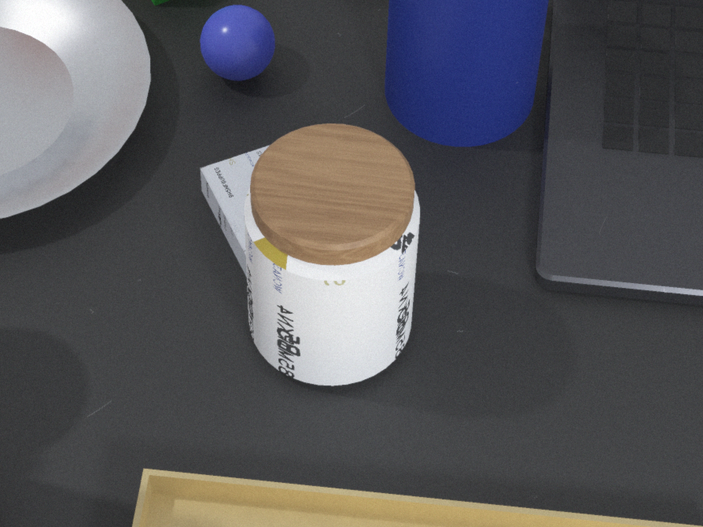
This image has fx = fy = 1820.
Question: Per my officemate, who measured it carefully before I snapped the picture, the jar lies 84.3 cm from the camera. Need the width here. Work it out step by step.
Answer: Depth = 84.3 cm (from the question)
Endpoints: (246, 254), (416, 254)
Size in pixels = 416 - 246 = 170 px
Actual size = depth * size in pixels / focal length = 84.3 * 170 / 1820 = 7.9 cm
